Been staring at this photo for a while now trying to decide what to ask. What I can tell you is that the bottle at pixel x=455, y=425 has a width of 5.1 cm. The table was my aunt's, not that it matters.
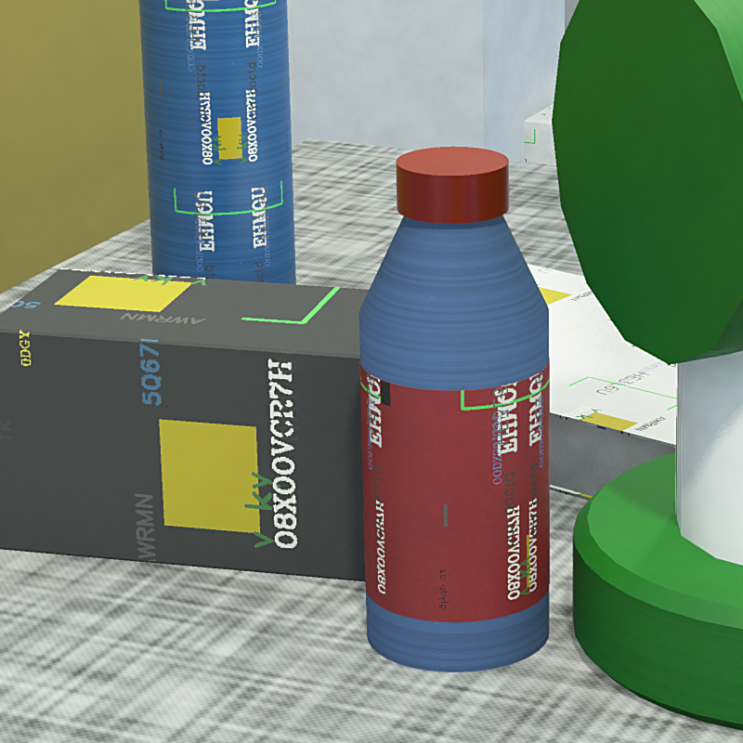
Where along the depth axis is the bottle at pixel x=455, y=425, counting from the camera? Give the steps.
Actual span ≈ 5.1 cm (your figure)
Edge pixels: (361, 409), (549, 409)
Span in pixels = 549 - 361 = 188 px
Focal length ≈ 2730 px
Depth = focal length × actual span / span in pixels = 2730 × 5.1 / 188 = 74.1 cm
